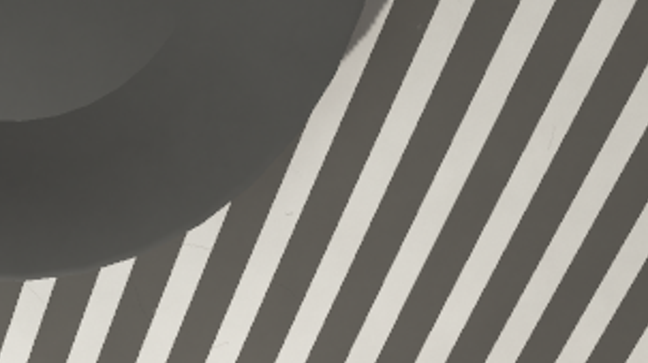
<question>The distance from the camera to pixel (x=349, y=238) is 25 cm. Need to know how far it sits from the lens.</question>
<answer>25 cm</answer>
